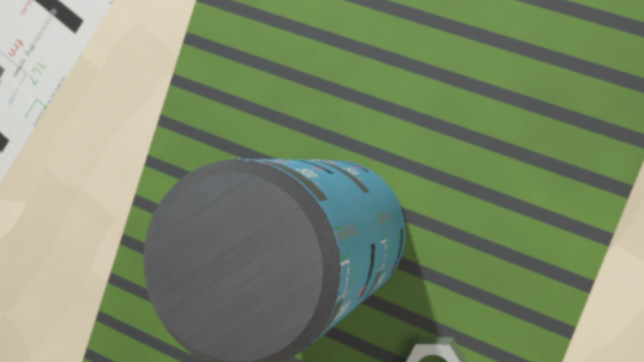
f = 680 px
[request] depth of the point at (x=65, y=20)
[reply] The camera sees the point at (x=65, y=20) at a depth of 1076 mm.
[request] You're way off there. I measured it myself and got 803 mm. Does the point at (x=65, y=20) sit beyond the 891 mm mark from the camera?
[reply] no
